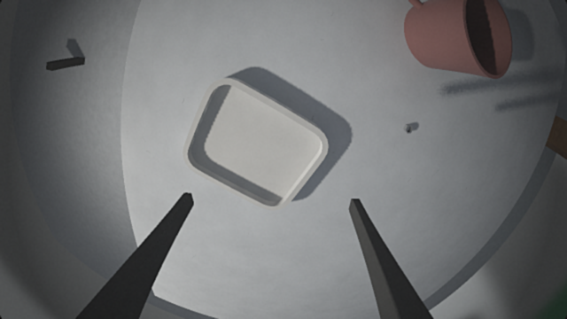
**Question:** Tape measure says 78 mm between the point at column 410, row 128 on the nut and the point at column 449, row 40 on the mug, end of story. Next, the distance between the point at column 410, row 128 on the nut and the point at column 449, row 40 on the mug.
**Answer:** 78 mm

